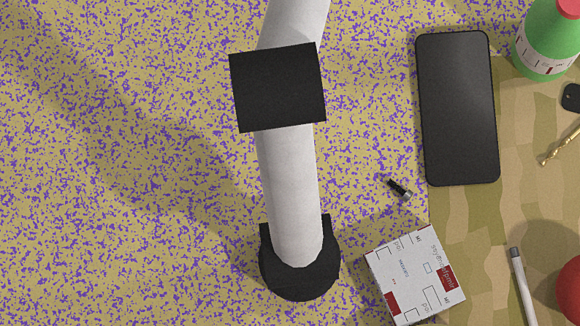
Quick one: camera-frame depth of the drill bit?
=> About 1.74 m
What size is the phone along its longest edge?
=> About 0.15 m
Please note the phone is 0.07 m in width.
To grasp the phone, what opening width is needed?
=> 0.07 m
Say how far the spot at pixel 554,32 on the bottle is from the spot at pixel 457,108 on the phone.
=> About 0.18 m
